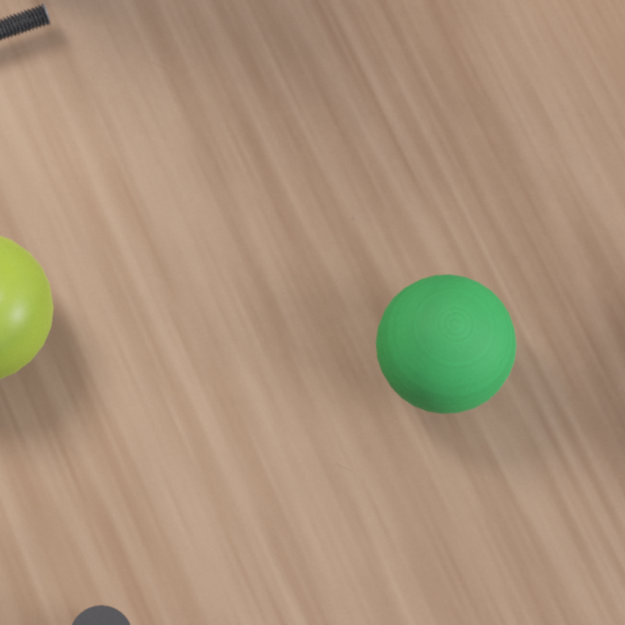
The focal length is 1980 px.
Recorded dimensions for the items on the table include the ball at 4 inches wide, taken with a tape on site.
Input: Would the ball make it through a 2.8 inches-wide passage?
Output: No
